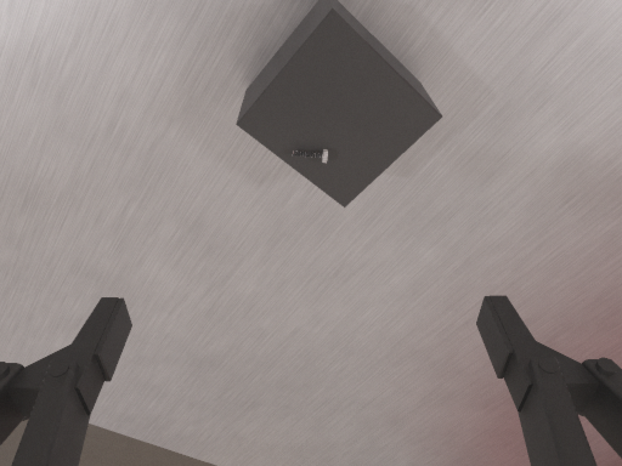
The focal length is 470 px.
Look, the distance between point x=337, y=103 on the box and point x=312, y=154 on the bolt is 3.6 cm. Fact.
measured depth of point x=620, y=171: 40.4 cm.
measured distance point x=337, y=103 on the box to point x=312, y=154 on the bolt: 3.6 cm.
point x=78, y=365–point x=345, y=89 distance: 21.3 cm.
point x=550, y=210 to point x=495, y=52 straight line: 16 cm.
